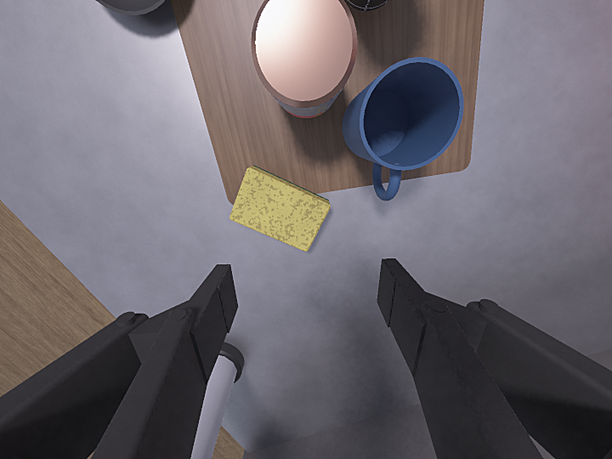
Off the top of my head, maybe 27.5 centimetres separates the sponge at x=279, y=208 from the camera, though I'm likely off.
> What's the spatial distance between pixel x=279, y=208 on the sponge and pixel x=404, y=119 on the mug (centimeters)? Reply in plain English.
About 17.8 centimetres apart.
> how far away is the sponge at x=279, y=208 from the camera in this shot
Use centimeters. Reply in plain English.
Looks like 28.8 centimetres.
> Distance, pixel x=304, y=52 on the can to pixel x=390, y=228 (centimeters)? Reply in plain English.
Looks like 23.4 centimetres.
